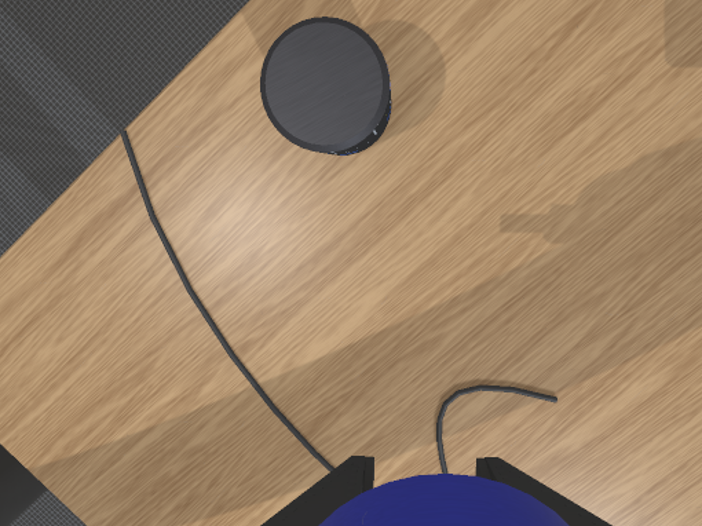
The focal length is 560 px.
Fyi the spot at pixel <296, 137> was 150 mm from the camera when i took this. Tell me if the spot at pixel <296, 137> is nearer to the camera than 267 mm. Yes
